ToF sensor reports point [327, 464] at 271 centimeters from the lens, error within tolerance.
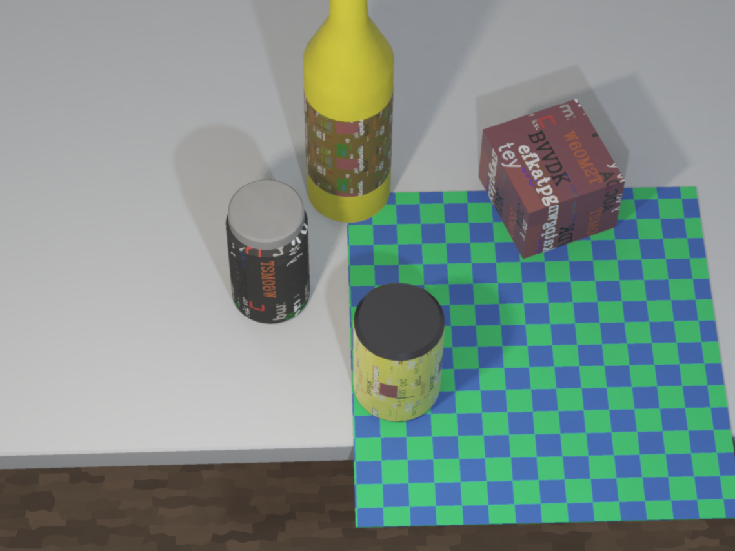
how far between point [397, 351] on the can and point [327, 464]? 112 centimeters
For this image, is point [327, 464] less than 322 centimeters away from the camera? Yes
